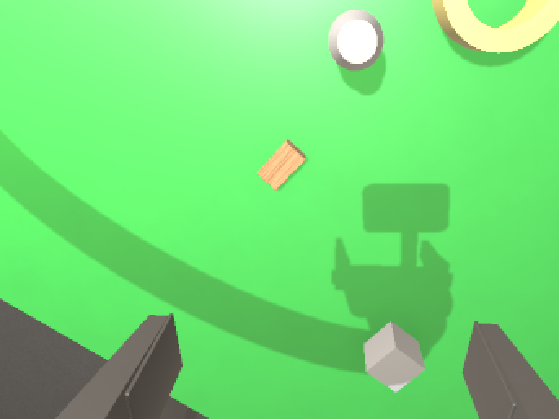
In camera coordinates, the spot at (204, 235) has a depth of 533 millimetres.
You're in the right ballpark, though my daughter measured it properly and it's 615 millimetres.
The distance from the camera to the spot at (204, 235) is 615 millimetres.
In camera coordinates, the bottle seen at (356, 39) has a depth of 370 millimetres.
